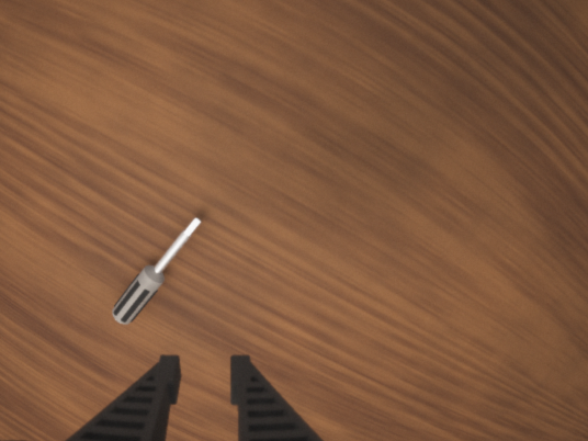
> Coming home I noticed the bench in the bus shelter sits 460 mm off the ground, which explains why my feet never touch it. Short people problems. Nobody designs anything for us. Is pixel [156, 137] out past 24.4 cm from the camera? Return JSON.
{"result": false}
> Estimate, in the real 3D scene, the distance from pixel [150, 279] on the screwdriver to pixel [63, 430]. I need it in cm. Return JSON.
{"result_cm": 18.5}
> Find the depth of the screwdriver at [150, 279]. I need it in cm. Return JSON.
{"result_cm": 18.9}
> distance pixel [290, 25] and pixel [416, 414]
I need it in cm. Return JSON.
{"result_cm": 23.9}
